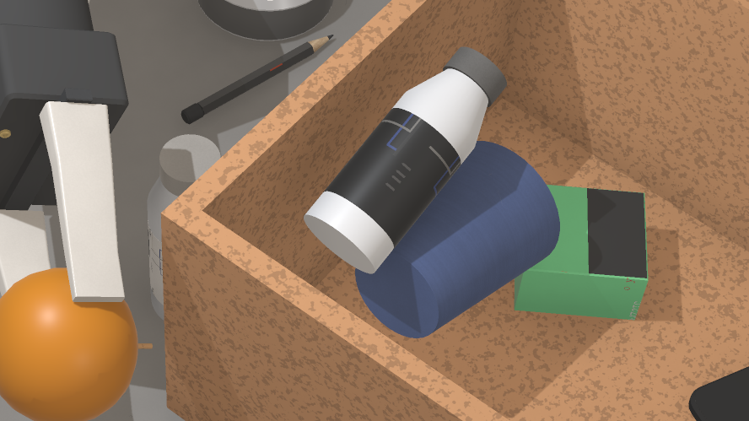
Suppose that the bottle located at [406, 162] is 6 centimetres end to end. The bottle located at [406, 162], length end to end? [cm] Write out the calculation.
True size = 6.0 cm, as given
No estimate is needed, so the answer is 6.0 cm.
